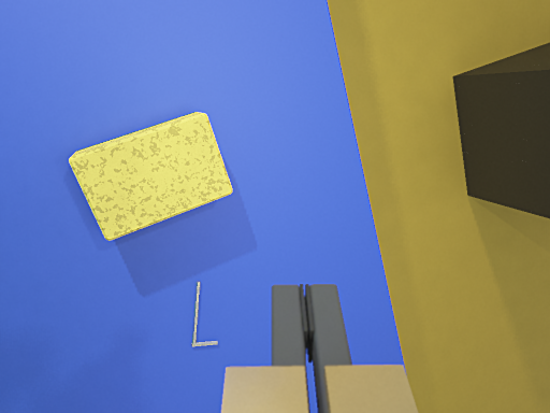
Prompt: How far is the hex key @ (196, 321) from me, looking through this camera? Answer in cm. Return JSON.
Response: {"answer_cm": 38.5}

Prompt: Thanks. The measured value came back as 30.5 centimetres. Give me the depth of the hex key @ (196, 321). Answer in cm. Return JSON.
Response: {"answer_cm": 30.5}

